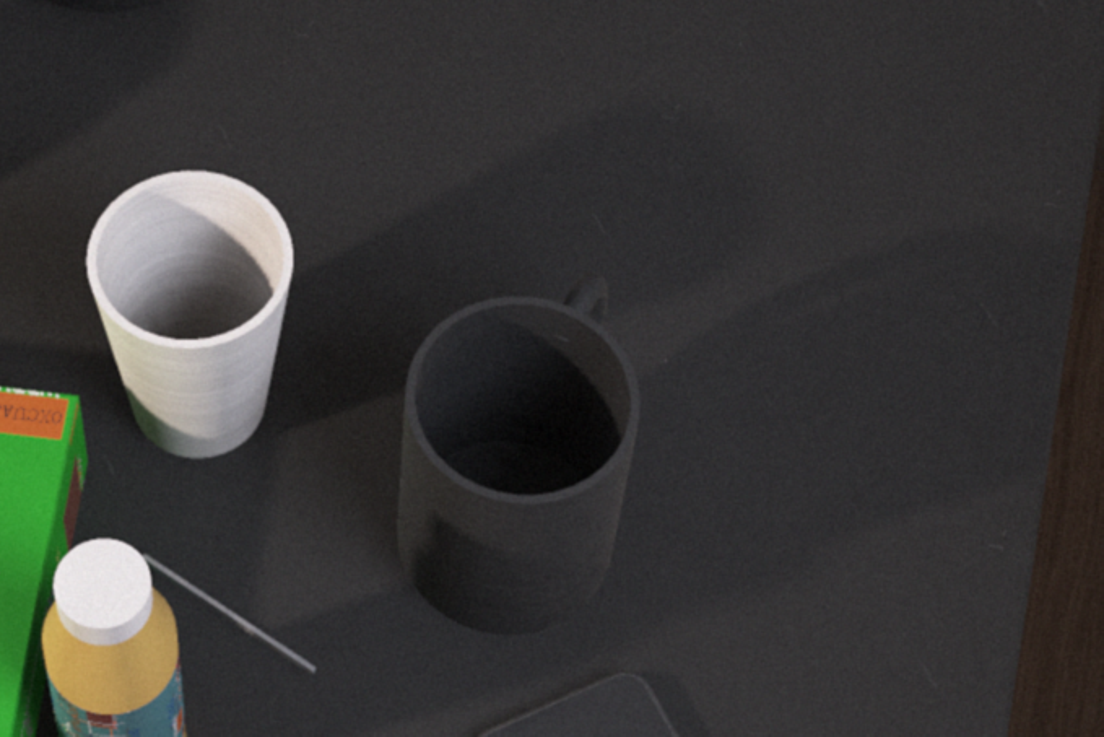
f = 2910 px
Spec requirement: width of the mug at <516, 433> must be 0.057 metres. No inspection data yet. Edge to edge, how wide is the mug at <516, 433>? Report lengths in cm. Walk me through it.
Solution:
Depth: about 95.7 cm
Endpoints: (402, 444), (629, 458)
Size in pixels = sqrt((629 - 402)^2 + (458 - 444)^2) = 227 px
True size = depth * size in pixels / focal length = 95.7 * 227 / 2910 = 7.5 cm
